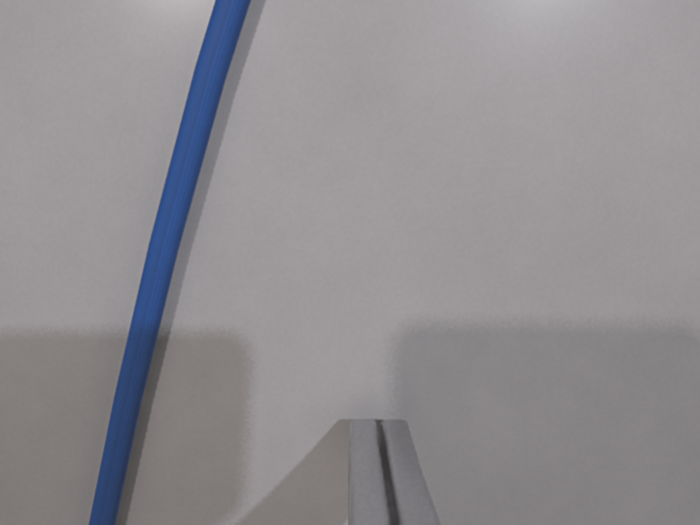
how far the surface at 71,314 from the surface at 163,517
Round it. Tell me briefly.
Approximately 5 centimeters.

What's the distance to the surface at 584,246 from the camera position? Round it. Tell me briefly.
Depth: 9 centimeters.

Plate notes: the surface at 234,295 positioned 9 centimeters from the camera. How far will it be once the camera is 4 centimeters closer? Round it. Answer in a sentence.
That would be 5 centimeters.

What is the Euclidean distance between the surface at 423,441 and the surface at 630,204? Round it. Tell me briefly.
Straight line: 7 centimeters.

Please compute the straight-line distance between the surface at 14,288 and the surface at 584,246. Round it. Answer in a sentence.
It comes to 12 centimeters.

